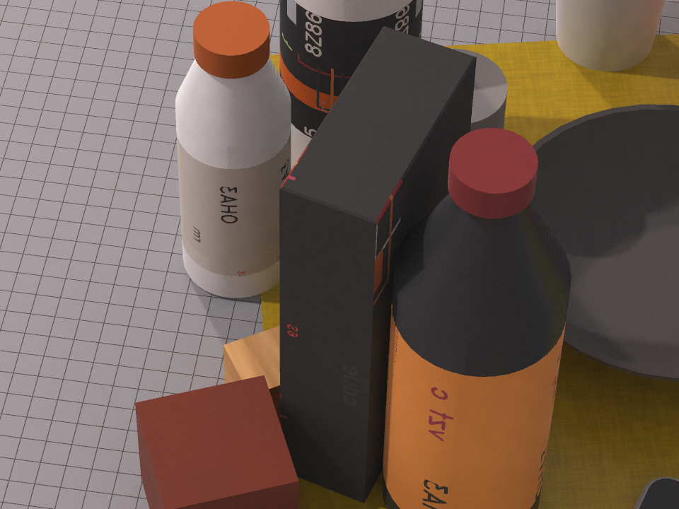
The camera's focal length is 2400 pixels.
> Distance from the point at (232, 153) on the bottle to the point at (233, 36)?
It's about 5 cm.
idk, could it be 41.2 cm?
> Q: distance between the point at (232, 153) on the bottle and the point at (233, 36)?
5 cm
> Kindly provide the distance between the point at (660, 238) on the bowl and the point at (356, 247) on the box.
Somewhere around 24.5 cm.
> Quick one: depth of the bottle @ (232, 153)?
About 95.4 cm from the camera.
